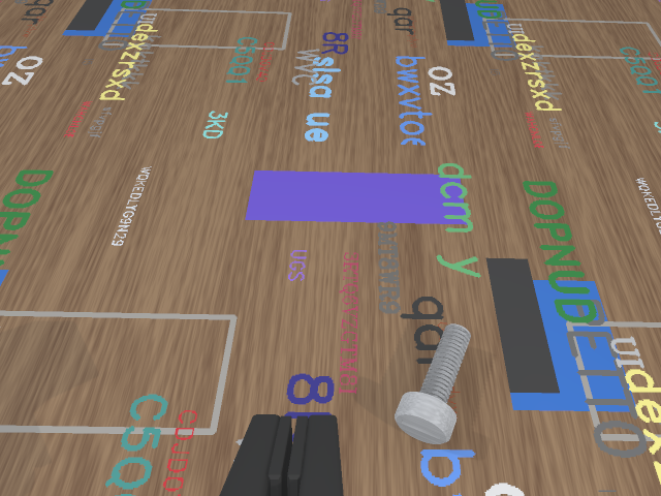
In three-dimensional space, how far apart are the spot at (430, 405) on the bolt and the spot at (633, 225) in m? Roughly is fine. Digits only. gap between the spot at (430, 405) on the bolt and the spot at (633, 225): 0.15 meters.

0.15

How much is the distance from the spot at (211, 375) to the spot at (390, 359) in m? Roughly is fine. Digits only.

0.07

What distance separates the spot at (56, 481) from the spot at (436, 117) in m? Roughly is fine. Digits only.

0.25

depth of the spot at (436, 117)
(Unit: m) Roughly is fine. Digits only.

0.31

